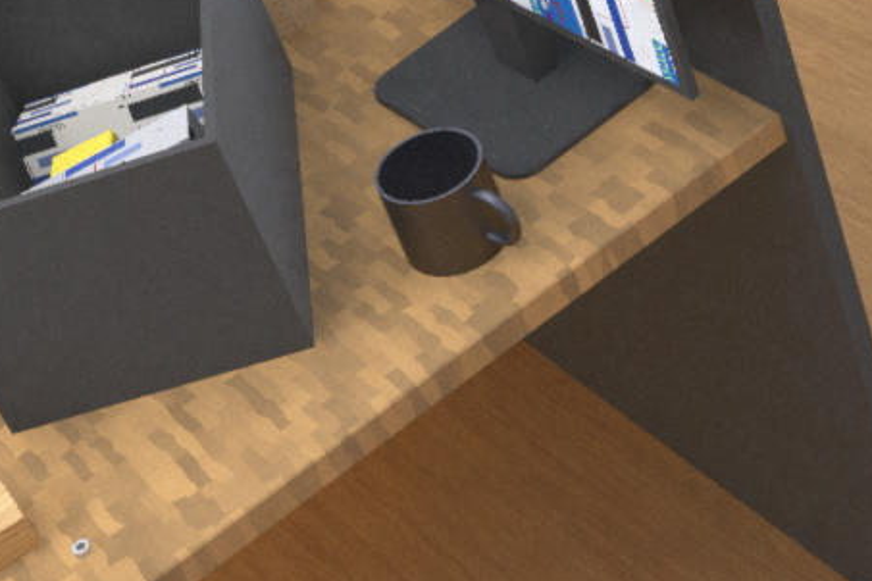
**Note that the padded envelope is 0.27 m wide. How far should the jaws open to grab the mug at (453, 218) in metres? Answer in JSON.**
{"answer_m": 0.09}

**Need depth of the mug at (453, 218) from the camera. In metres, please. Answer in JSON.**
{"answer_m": 1.82}

